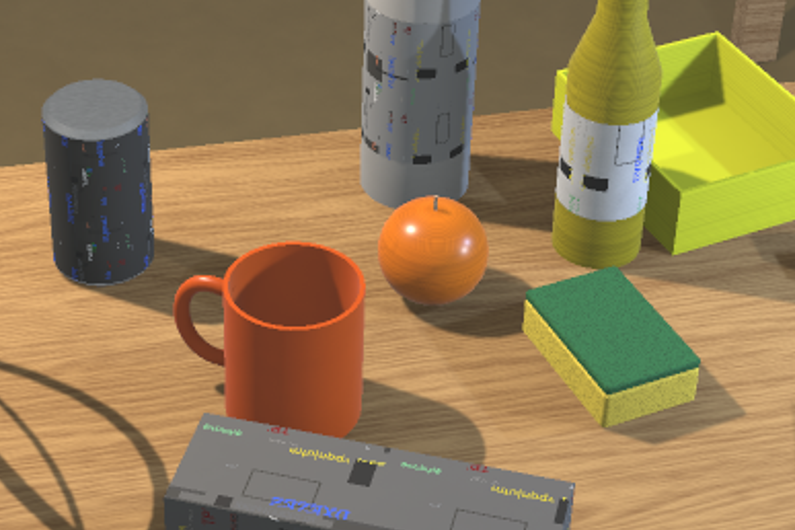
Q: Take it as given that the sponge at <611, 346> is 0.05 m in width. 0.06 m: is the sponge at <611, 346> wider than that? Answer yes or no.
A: no
